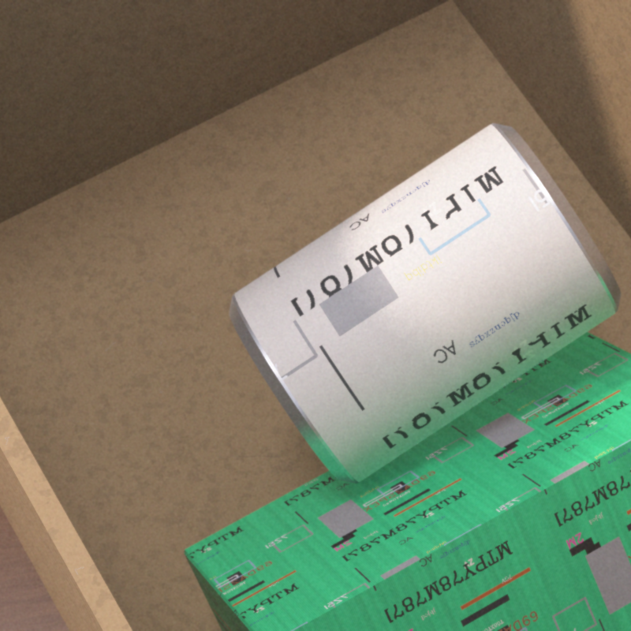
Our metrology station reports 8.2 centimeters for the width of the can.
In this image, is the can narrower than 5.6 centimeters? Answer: No.
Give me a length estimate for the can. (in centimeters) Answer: 12.3 centimeters end to end.
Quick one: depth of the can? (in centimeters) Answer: That's 78.3 centimeters.
